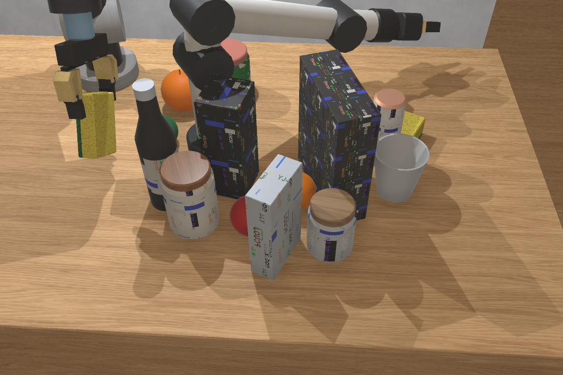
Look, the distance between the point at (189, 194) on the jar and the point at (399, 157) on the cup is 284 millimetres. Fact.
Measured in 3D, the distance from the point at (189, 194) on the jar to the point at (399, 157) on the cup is 284 millimetres.
